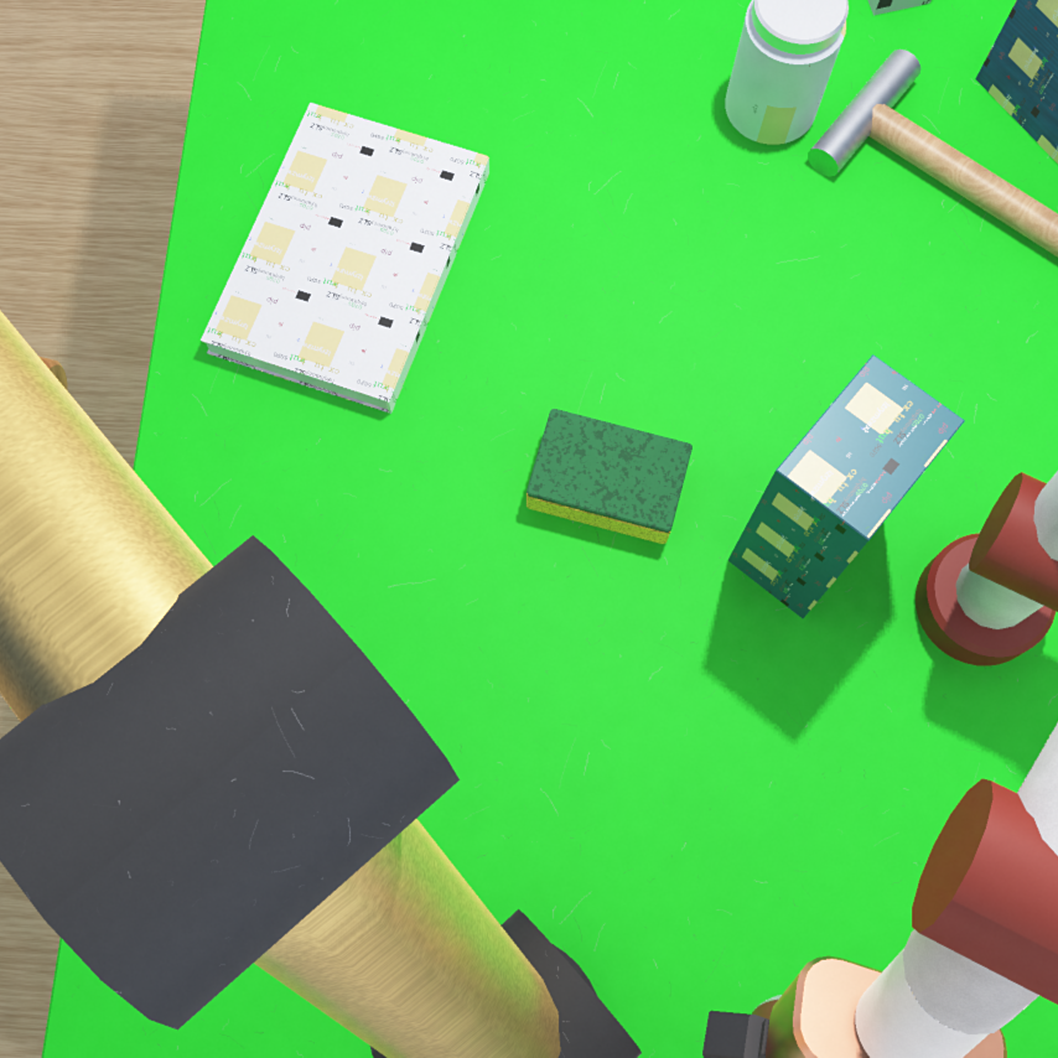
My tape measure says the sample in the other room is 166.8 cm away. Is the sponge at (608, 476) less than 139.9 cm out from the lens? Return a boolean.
True
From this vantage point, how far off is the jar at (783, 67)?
The range from the camera to the jar at (783, 67) is 93.7 cm.
